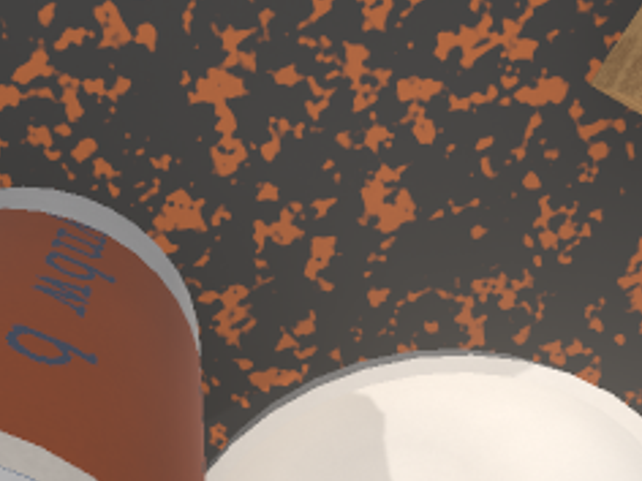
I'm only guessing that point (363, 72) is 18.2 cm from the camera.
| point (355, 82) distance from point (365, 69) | 0.3 cm |
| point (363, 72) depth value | 14.7 cm |
